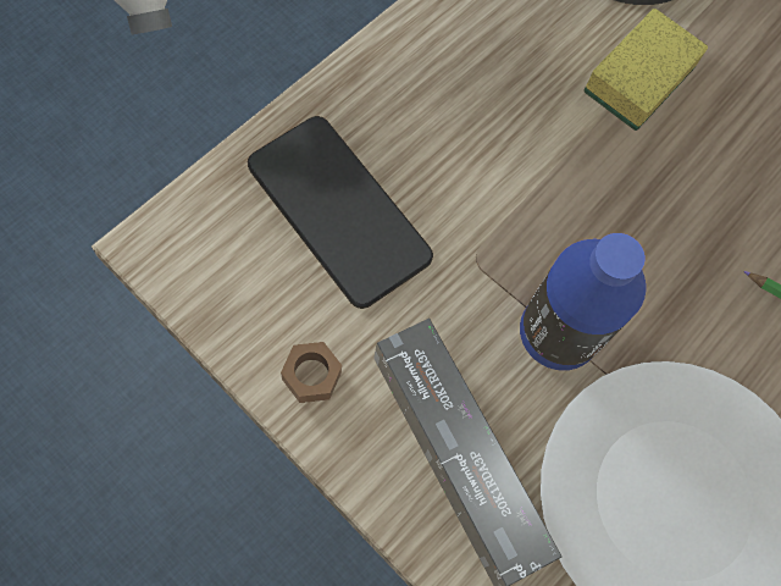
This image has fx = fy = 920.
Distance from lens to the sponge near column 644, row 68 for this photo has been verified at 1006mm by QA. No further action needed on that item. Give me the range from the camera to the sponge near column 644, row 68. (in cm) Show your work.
Distance = 100.6 cm (from the question)
No estimate is needed, so the answer is 100.6 cm.
